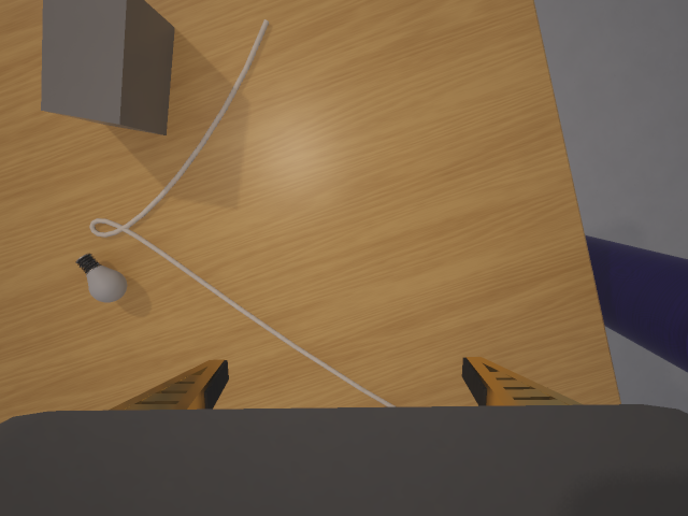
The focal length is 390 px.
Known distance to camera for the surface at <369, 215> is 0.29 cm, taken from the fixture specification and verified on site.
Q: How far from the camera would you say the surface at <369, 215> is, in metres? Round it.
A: Roughly 0.29 m. The 0.29 cm figure must have the wrong number or unit.
